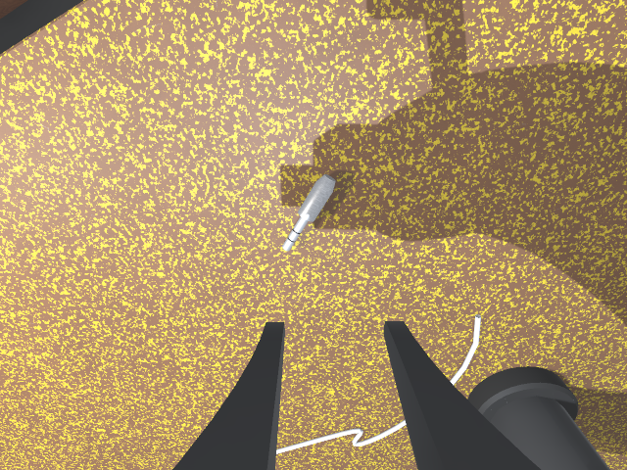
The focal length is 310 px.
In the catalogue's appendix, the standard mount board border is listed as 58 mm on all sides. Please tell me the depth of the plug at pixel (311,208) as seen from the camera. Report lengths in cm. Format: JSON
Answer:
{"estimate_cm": 20.7}
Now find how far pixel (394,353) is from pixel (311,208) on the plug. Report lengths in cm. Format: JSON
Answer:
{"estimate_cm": 12.2}
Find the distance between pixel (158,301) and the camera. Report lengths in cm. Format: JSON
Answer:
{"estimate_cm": 25.9}
